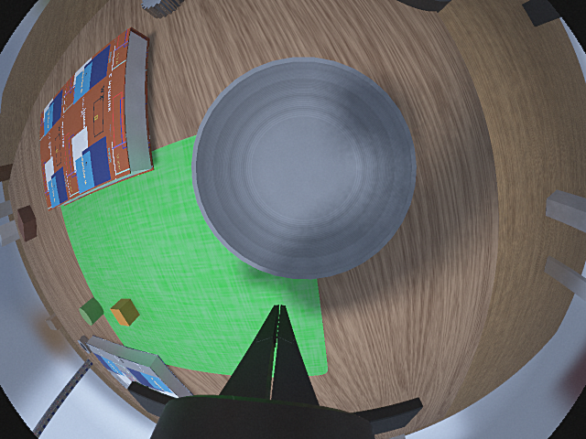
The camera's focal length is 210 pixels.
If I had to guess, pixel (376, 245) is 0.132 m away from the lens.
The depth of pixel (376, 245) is 0.115 m.
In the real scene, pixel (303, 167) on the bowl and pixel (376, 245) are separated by 0.066 m, point to point.
